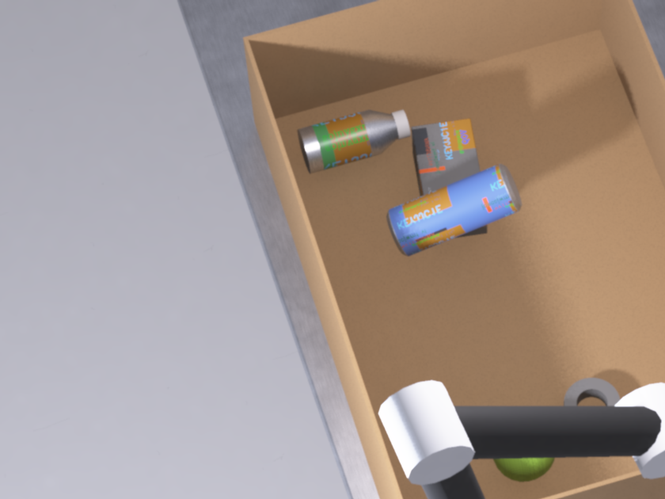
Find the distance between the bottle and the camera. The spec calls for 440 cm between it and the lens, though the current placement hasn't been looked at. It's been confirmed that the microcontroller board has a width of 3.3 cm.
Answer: ~335 cm
